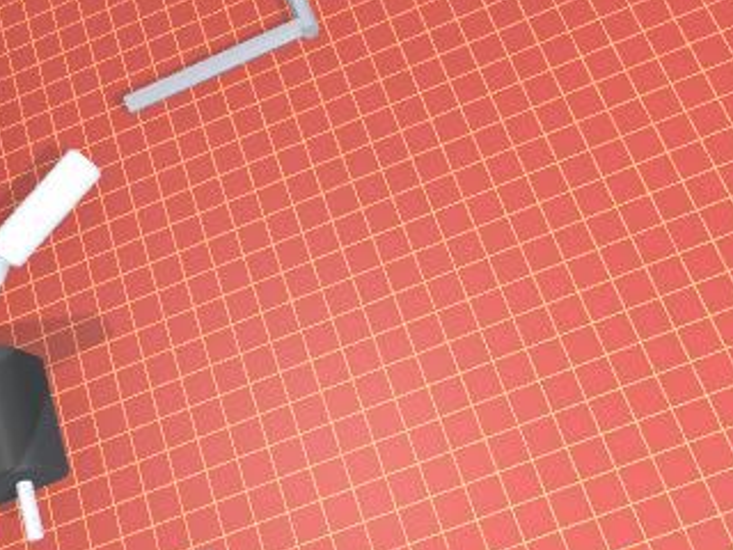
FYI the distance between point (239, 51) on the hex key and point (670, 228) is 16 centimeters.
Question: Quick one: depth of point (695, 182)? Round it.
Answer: around 24 centimeters

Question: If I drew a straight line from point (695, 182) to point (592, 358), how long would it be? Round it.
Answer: around 7 centimeters

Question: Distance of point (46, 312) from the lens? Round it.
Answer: around 27 centimeters

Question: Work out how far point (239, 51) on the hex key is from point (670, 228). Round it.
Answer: 16 centimeters

